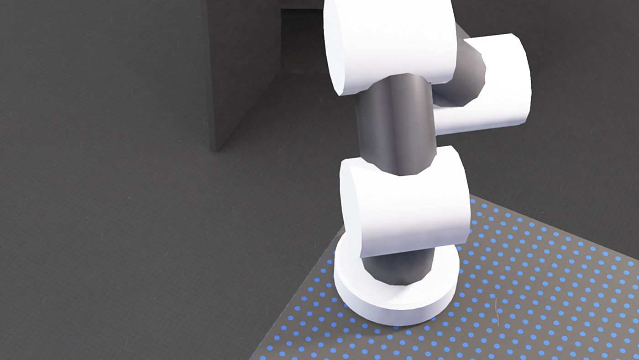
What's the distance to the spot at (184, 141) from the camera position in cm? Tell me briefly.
Approximately 238.8 centimeters.
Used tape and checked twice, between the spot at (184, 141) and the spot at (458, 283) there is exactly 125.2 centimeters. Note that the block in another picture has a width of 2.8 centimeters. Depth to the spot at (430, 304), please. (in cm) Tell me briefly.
Depth: 116.8 centimeters.
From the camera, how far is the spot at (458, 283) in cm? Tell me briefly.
The depth is 122.5 centimeters.
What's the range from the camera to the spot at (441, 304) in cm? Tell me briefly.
118.4 centimeters from the camera.
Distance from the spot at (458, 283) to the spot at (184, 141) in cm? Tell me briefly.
Straight line: 125.2 centimeters.
